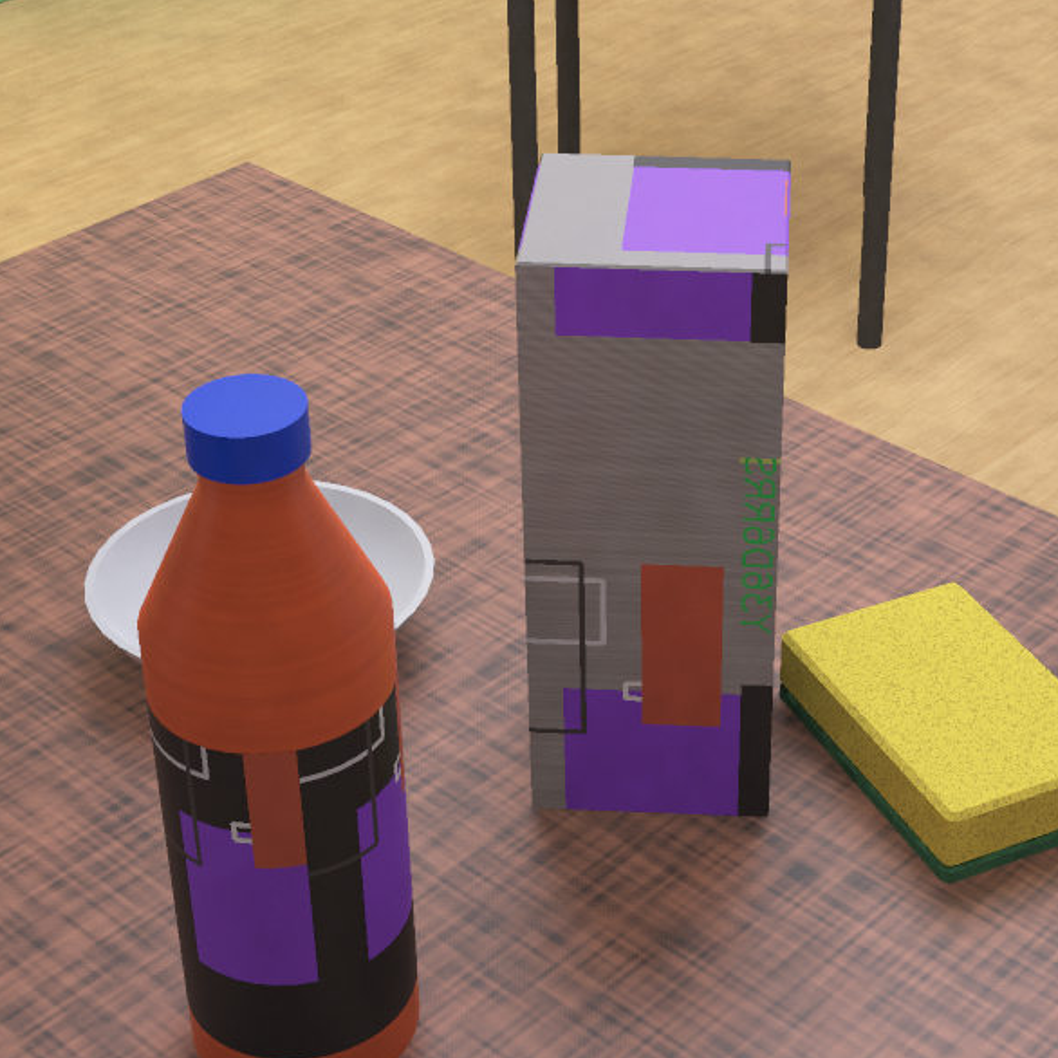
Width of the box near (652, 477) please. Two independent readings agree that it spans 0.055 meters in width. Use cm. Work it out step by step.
Actual size = 5.5 cm (your figure)
There's nothing to calculate: the width is 5.5 cm.
